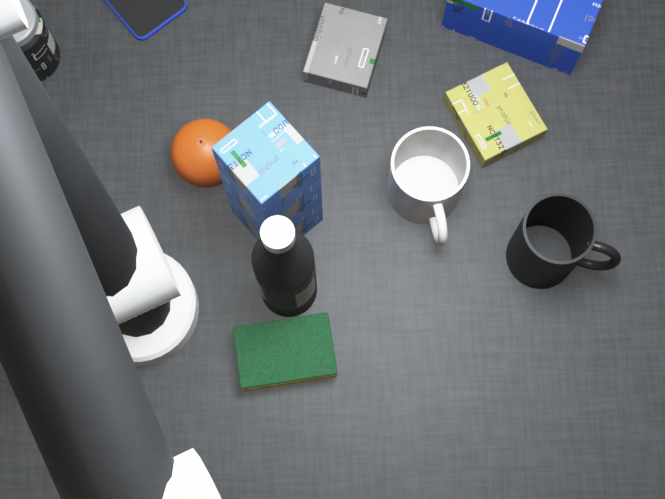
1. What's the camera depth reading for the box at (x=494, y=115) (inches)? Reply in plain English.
Roughly 46.9 inches from the viewpoint.
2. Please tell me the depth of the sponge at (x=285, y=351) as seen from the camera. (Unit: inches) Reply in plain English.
It's about 44.4 inches away.
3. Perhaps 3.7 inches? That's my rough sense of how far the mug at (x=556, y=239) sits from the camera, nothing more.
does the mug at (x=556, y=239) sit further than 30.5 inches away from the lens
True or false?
True
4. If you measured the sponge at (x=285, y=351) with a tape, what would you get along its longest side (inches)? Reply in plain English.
About 4 inches, I think.
